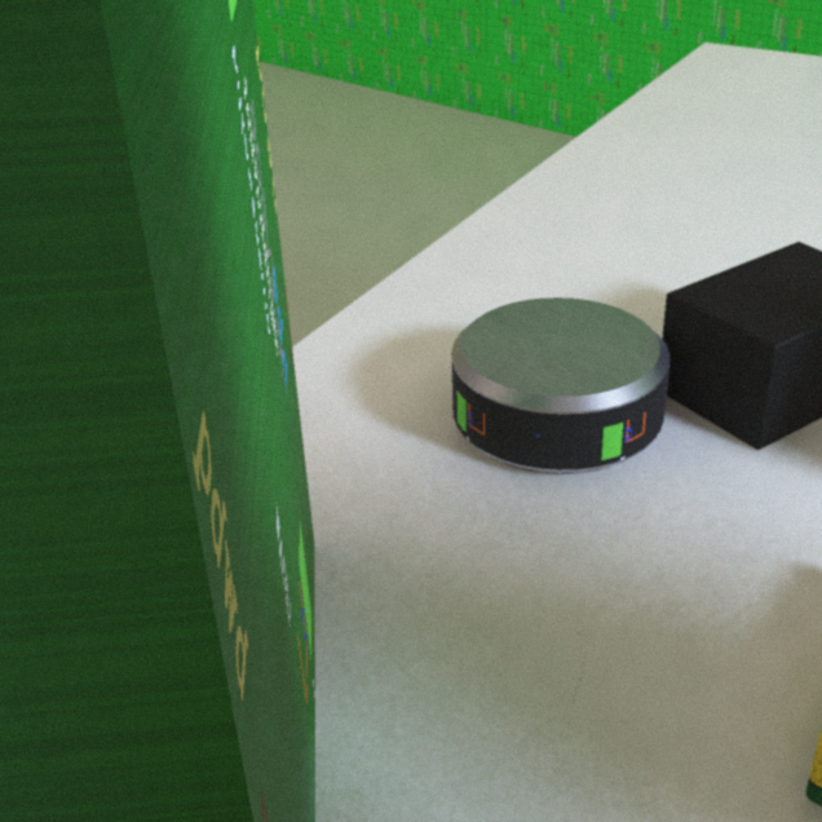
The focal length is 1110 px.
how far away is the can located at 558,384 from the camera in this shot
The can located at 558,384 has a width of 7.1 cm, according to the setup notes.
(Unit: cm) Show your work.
Real size = 7.1 cm (your figure)
Edges: (453, 385), (667, 385)
Size in the image = 667 - 453 = 214 px
Distance from the camera = focal length * real size / size in the image = 1110 * 7.1 / 214 = 36.8 cm
